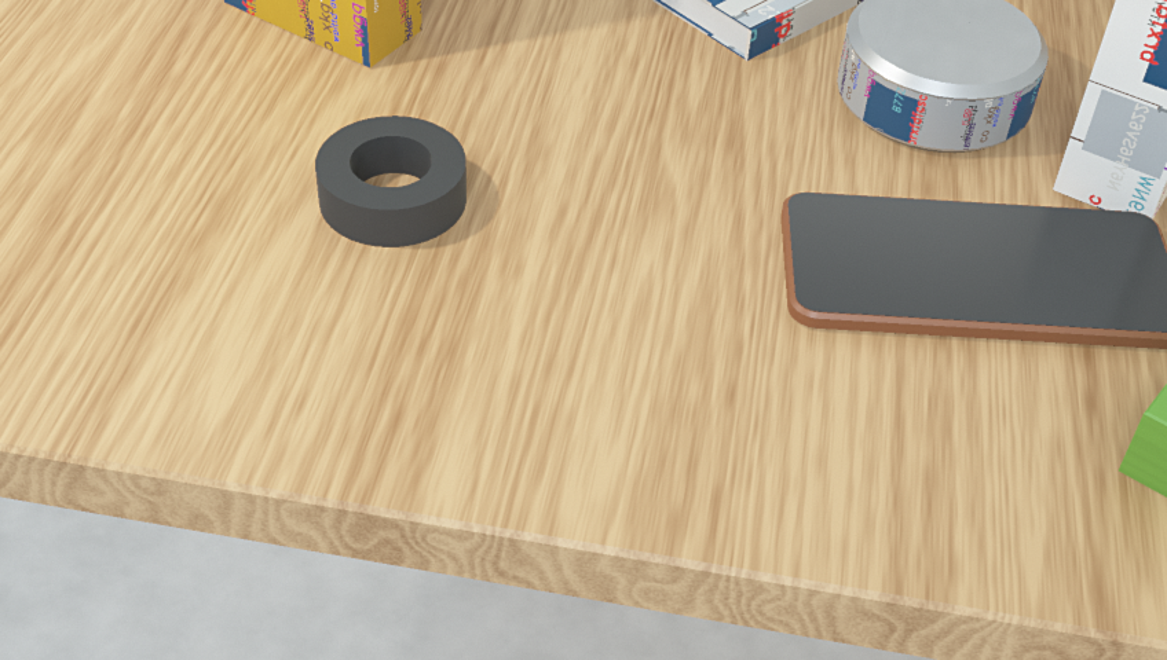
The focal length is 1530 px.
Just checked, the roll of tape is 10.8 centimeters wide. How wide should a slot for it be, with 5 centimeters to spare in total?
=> That would be 15.8 centimeters.
